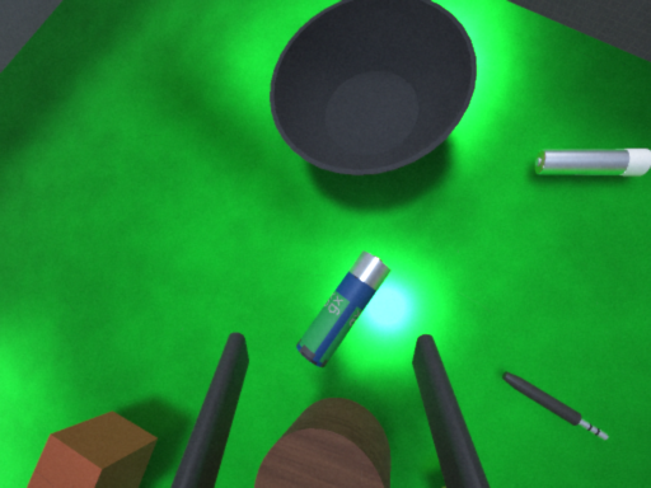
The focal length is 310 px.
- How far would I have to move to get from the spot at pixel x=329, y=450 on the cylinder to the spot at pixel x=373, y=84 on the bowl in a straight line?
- 22.1 centimeters
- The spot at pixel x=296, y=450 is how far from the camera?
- 14 centimeters
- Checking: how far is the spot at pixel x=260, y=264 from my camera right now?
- 21.5 centimeters
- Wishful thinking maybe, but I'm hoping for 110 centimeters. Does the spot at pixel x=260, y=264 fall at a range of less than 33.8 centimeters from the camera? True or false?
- true
